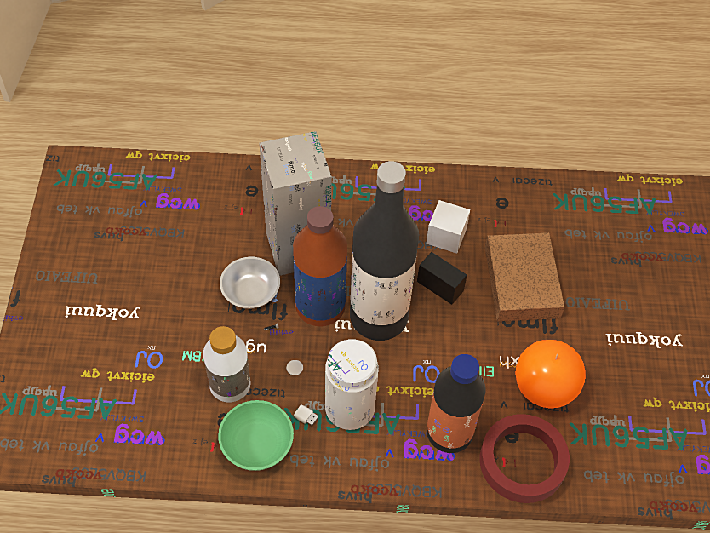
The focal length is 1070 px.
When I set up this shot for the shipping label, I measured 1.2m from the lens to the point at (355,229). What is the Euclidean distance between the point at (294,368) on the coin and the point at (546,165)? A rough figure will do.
1.2m
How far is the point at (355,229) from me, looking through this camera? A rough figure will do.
1.2m
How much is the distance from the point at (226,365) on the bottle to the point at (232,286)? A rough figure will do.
0.2m
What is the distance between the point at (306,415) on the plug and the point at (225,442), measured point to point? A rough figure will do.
0.1m
